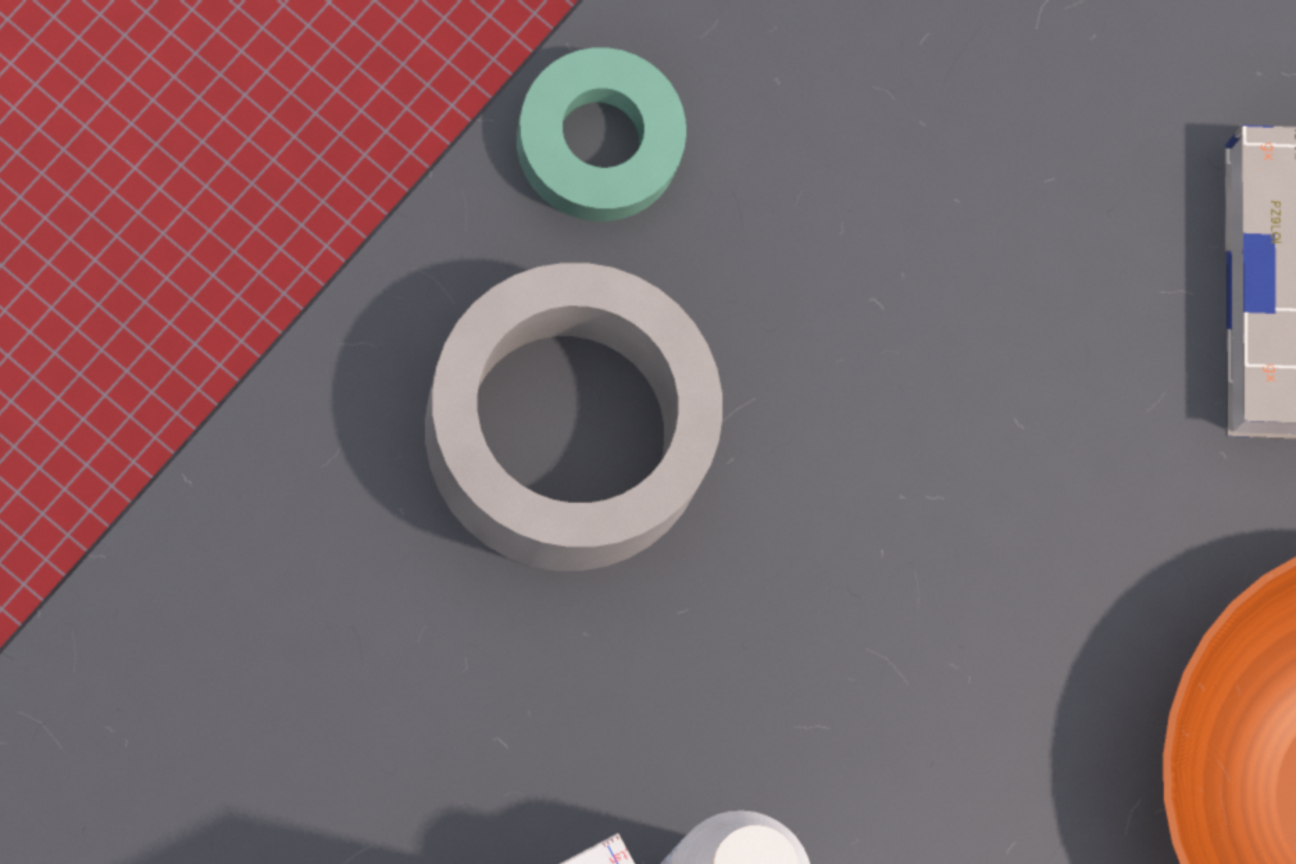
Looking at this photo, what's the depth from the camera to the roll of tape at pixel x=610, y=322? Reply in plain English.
It's 1.67 m away.
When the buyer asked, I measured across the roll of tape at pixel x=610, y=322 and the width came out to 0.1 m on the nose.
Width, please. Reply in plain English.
0.1 m wide.
